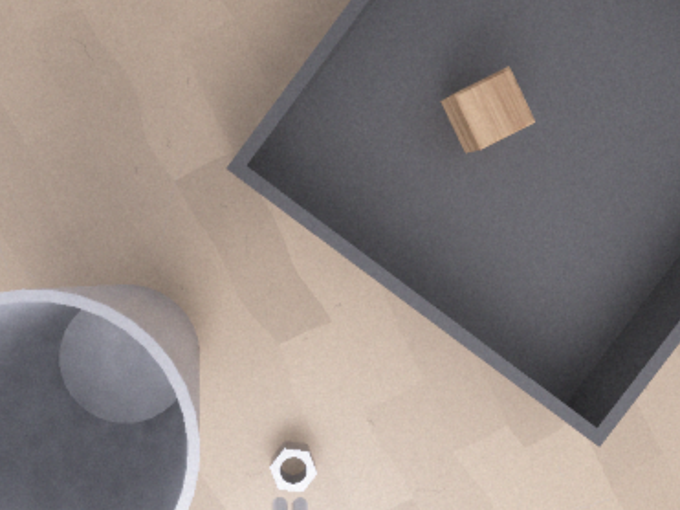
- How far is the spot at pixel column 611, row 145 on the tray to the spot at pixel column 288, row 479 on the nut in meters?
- 0.182 m
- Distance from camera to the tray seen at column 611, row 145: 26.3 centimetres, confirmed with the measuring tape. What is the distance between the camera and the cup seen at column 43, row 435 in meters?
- 0.225 m
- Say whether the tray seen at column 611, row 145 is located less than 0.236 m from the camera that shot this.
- no
